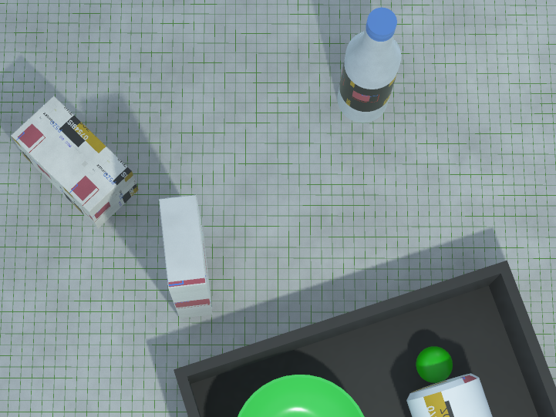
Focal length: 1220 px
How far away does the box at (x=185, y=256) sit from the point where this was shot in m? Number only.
1.21
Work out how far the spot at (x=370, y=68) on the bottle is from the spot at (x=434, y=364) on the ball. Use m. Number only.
0.32
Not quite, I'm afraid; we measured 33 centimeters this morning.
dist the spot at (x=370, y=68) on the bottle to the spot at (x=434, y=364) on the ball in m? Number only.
0.33
